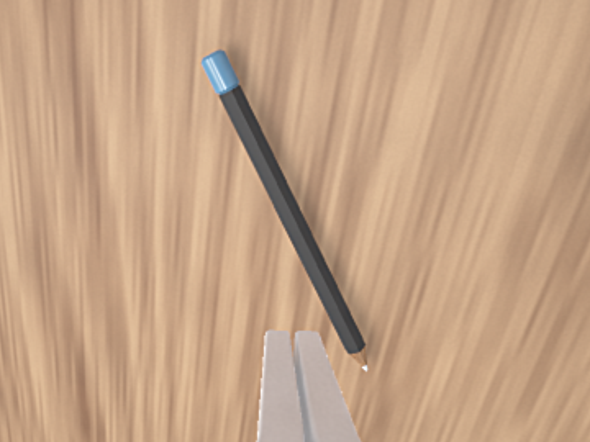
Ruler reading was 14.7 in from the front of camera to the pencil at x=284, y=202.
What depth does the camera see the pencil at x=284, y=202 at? 14.7 in from the camera.
